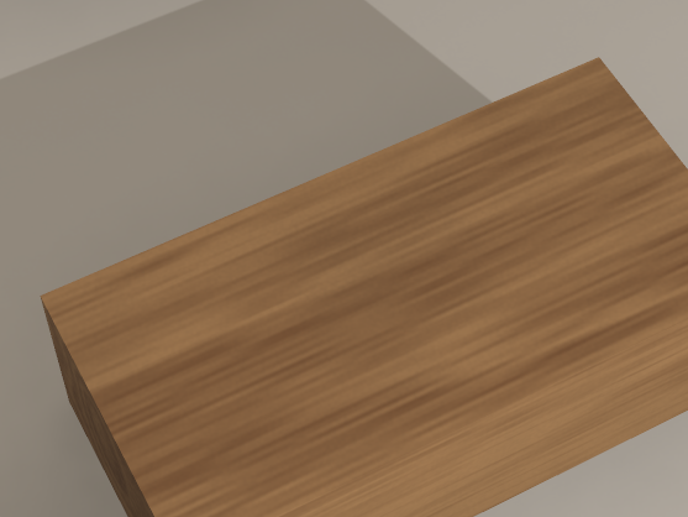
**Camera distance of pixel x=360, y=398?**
Approx. 280 mm.

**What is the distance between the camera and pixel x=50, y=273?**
Approx. 333 mm.

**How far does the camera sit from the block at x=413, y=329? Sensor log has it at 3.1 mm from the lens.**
That 3.1 mm doesn't fit this picture. I'd estimate 286 mm.

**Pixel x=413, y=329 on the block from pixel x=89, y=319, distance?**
Approx. 50 mm.

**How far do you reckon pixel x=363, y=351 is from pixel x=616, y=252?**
Approx. 44 mm.

